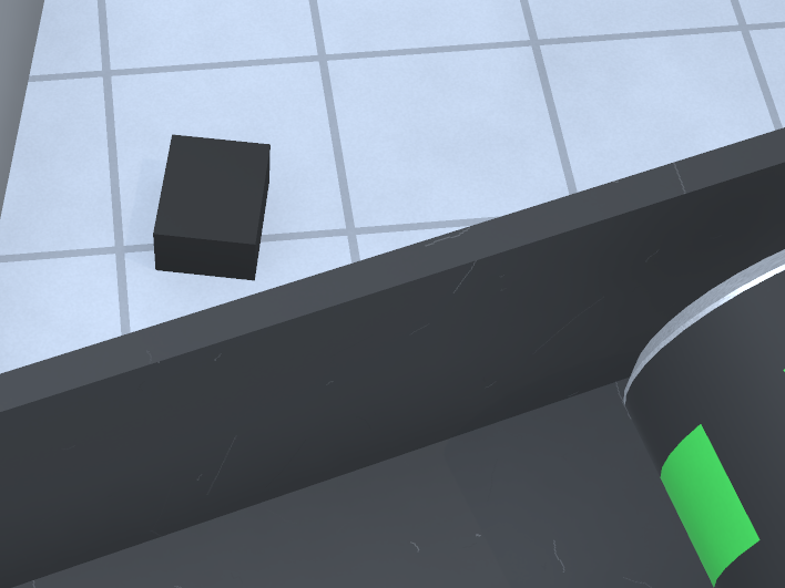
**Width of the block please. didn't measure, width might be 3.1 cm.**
I'd say 2.6 cm.

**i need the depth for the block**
40.4 cm.

